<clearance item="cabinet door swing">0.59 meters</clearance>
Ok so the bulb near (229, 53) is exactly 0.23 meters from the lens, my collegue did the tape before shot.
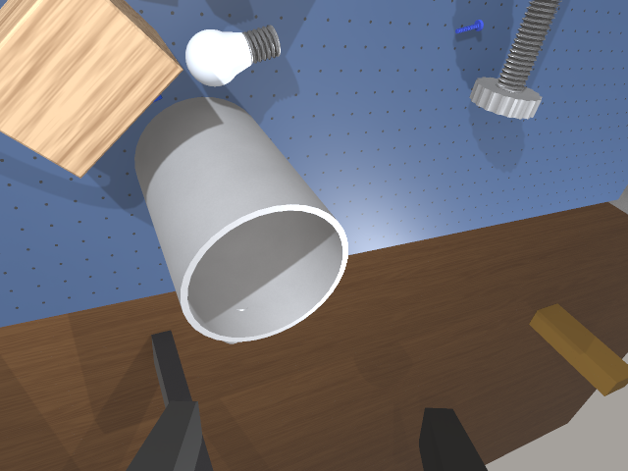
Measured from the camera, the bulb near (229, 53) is 0.23 meters away.
